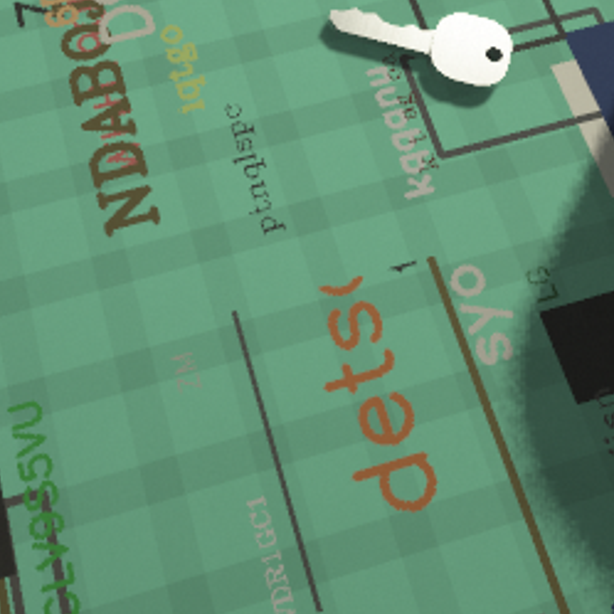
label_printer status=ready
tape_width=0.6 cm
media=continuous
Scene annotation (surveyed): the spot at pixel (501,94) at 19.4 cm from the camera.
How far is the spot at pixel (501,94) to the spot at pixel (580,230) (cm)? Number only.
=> 4.4
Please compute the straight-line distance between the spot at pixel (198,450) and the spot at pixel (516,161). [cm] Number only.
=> 11.8
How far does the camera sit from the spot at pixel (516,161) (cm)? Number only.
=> 19
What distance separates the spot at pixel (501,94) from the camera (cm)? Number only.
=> 19.4
